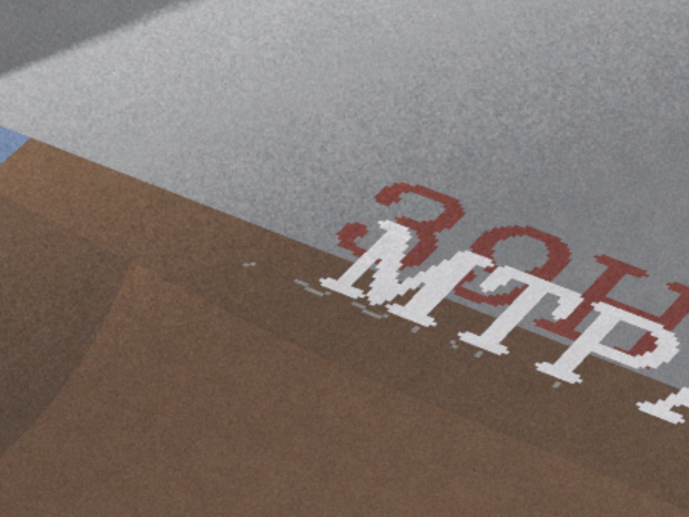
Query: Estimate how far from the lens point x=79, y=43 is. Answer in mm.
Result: 486 mm
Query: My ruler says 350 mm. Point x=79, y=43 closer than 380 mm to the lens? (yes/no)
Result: yes
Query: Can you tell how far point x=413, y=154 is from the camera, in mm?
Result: 342 mm
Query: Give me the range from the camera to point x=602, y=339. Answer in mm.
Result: 327 mm
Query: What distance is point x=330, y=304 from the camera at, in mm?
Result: 329 mm
